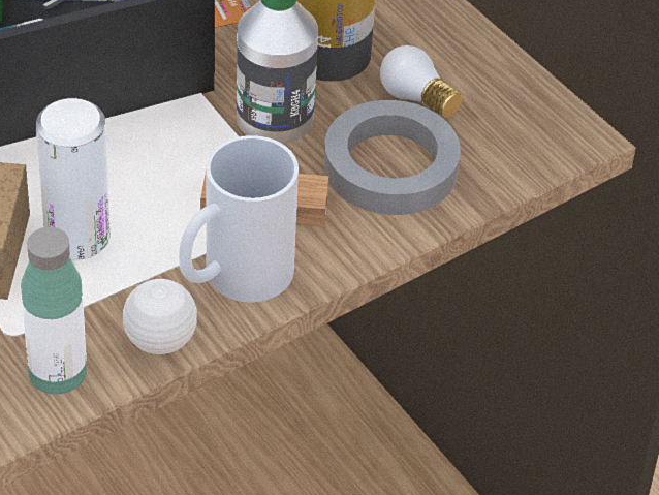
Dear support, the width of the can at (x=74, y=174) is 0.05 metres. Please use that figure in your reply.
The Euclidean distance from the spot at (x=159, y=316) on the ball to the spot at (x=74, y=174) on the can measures 0.12 metres.
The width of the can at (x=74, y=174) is 0.05 metres.
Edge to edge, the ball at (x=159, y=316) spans 0.05 metres.
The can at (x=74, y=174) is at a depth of 1.41 metres.
